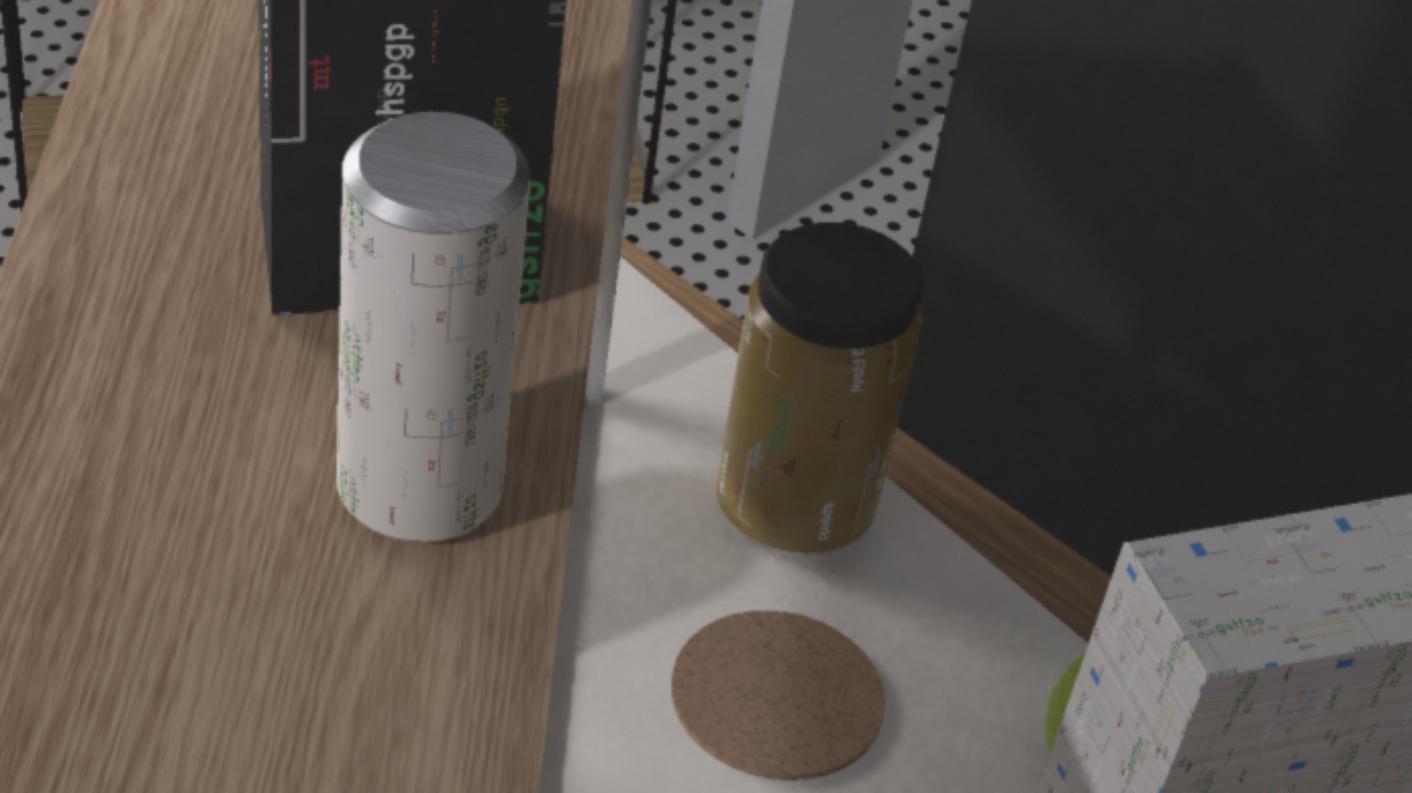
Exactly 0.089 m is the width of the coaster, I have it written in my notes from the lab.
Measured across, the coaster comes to 0.089 m.
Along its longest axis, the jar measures 0.146 m.
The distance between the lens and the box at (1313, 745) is 0.844 m.
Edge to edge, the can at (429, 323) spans 0.051 m.
